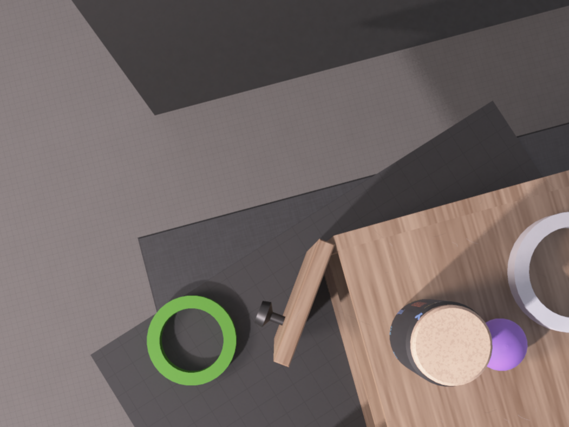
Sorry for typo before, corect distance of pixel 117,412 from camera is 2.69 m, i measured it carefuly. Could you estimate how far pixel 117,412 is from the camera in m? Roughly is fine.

Using the given value, 2.69 m.

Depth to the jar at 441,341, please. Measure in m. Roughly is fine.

0.92 m.

